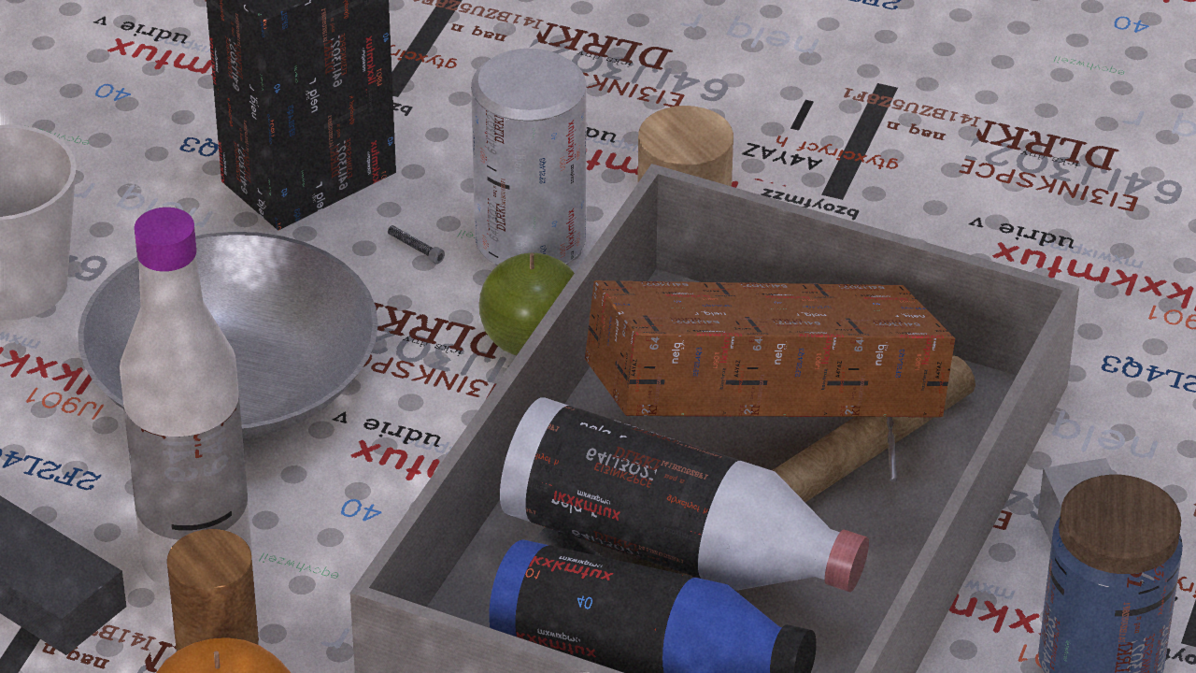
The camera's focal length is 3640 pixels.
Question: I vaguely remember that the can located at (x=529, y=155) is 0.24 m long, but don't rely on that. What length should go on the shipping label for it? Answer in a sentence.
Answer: The longest visible dimension of the can located at (x=529, y=155) is 0.12 m.

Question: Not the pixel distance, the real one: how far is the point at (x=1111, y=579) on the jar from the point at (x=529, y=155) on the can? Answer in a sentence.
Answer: A straight line from the point at (x=1111, y=579) on the jar to the point at (x=529, y=155) on the can would be 0.45 m long.

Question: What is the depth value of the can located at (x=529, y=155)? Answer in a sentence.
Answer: In camera coordinates, the can located at (x=529, y=155) has a depth of 2.08 m.

